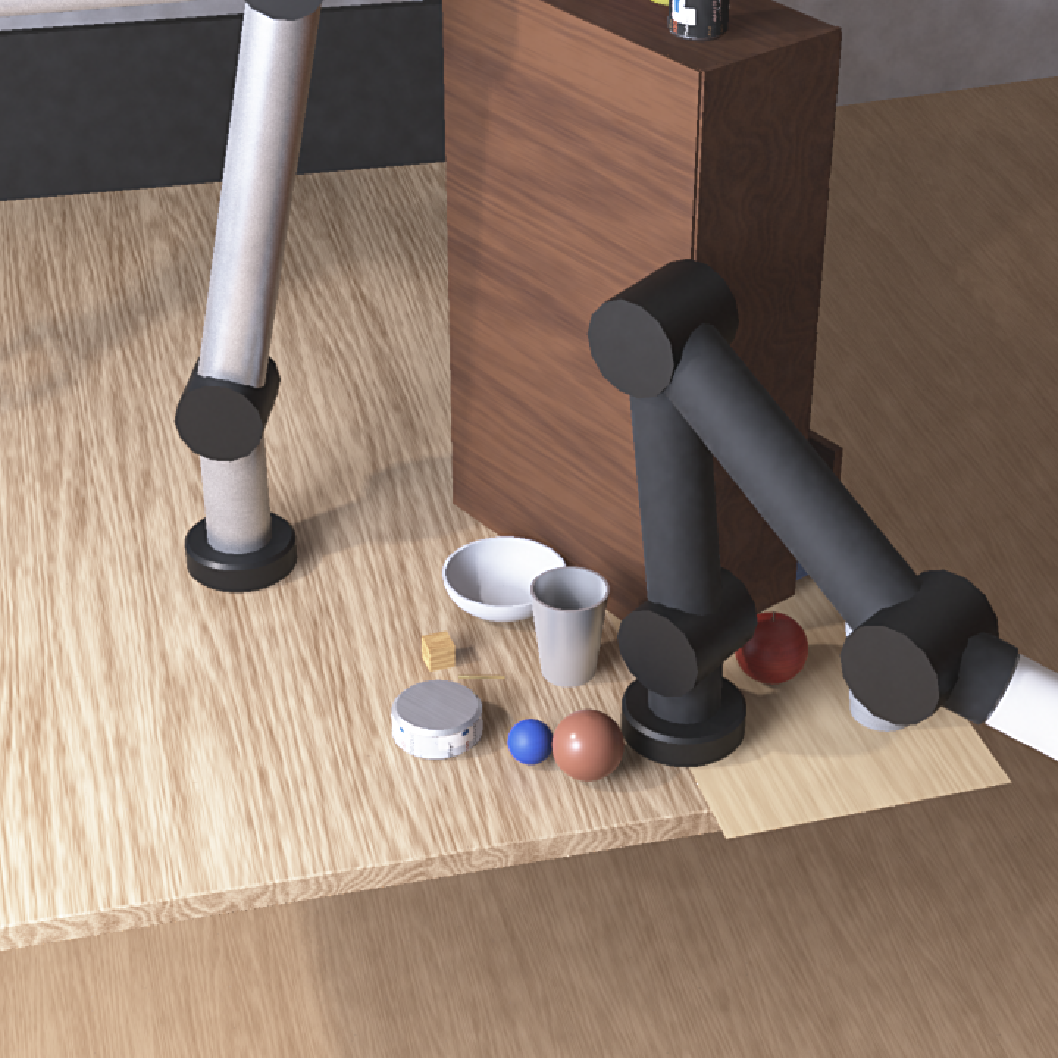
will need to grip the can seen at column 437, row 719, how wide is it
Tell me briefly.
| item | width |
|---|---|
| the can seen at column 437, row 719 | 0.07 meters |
0.07 meters
